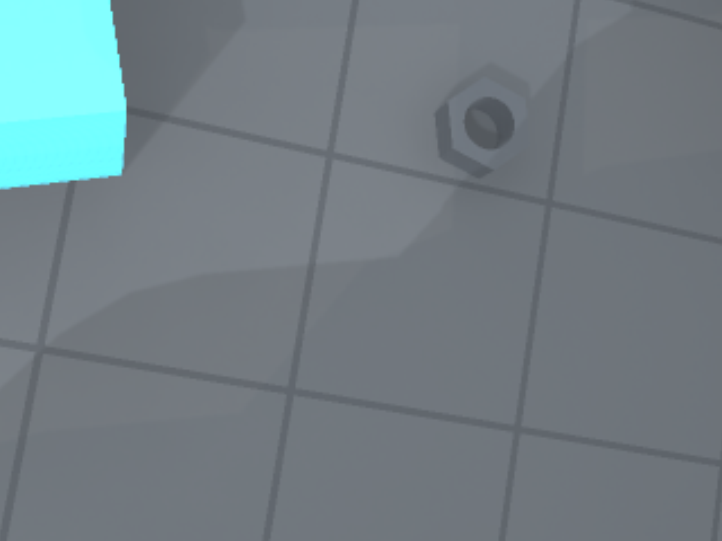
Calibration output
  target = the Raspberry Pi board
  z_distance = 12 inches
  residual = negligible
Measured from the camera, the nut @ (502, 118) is 5 inches away.
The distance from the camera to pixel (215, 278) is 4 inches.
